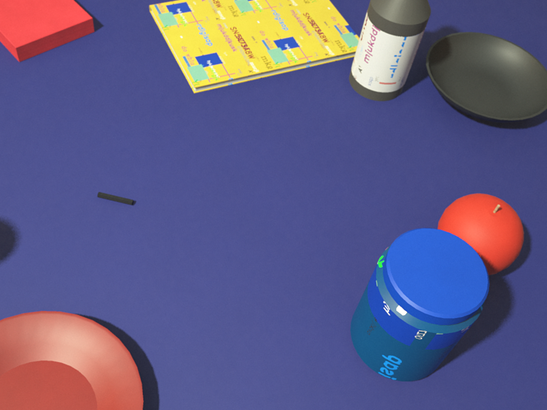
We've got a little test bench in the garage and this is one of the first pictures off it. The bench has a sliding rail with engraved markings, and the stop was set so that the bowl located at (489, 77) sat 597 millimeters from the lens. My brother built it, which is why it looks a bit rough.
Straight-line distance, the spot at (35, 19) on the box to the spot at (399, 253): 388 millimeters.
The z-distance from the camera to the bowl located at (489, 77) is 597 millimeters.
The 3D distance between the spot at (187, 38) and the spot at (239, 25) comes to 53 millimeters.
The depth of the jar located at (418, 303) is 339 millimeters.
